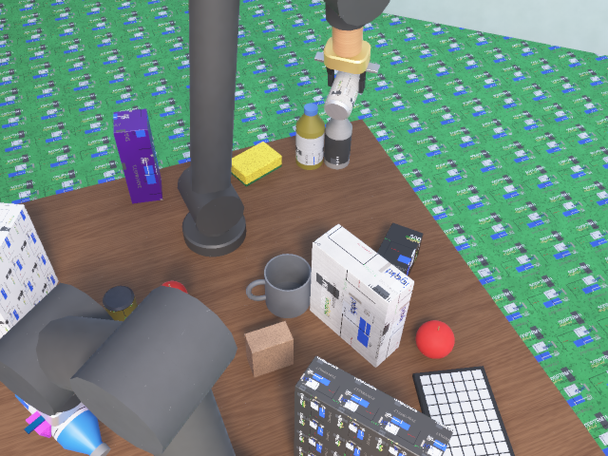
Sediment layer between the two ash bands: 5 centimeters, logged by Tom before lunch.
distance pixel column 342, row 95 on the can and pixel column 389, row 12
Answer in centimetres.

around 267 centimeters

